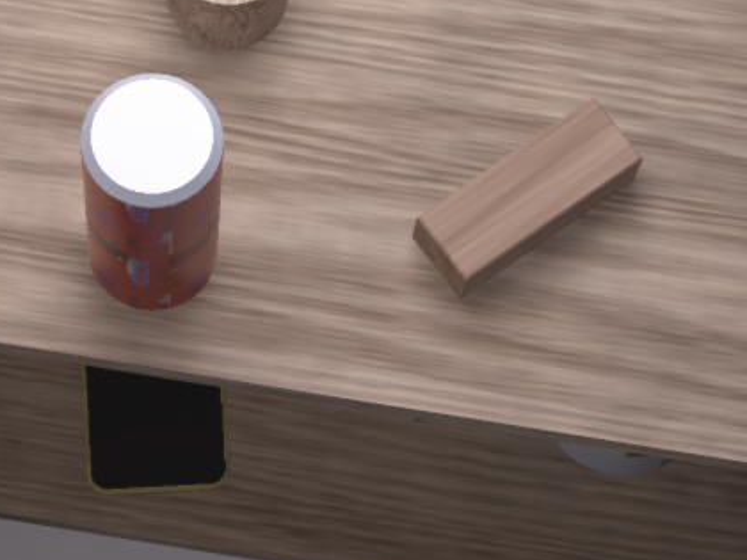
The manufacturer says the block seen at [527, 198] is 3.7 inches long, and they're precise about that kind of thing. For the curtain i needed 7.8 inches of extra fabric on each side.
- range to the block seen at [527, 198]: 47.4 inches.
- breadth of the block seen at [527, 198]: 1.4 inches.
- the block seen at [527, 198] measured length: 3.7 inches.
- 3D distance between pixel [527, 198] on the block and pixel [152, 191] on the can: 7.5 inches.
